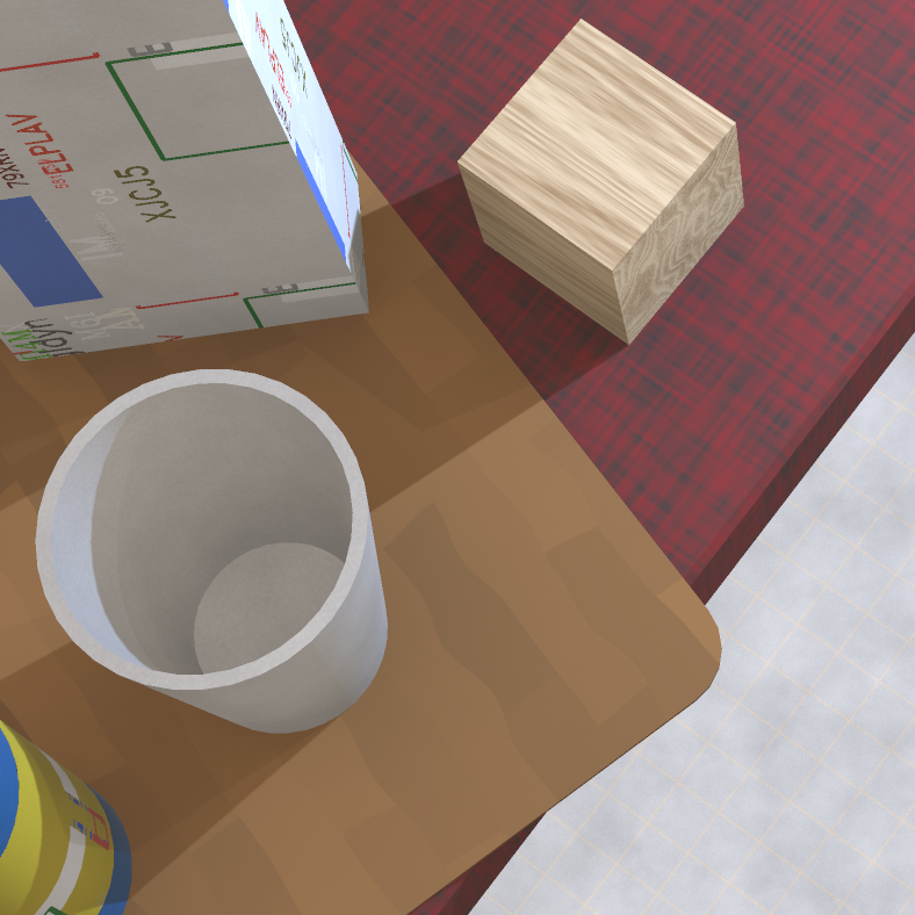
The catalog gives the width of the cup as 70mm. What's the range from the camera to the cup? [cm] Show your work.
Actual size = 7.0 cm (as stated)
Opposite edges: (55, 468), (384, 605)
Size in the image = sqrt((384 - 55)**2 + (605 - 468)**2) = 356 px
Focal length ~ 2570 px
Distance from the camera = focal length * actual size / size in the image = 2570 * 7.0 / 356 = 50.5 cm
